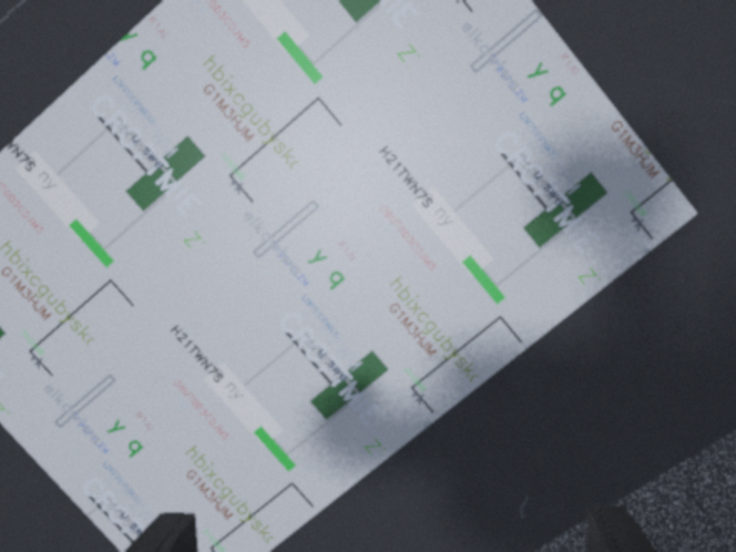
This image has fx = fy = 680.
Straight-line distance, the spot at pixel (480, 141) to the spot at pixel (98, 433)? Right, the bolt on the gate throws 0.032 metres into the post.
0.214 metres.

